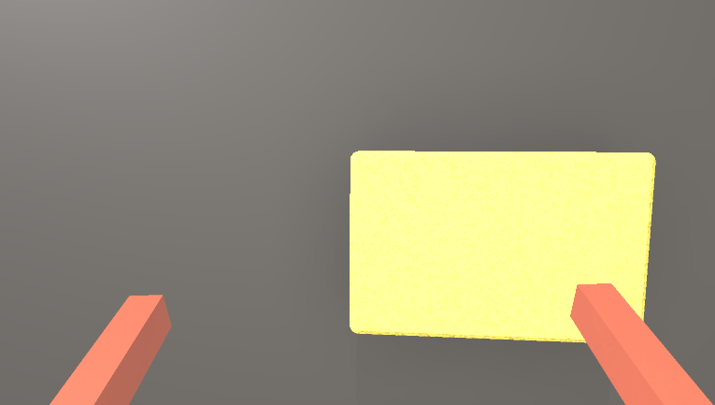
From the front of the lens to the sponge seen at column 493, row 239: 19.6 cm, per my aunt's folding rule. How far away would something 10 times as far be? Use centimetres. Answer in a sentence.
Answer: That would be 196 cm.
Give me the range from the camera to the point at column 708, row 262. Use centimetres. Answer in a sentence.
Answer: Seen from the camera, the point at column 708, row 262 lies at a depth of 22.5 cm.
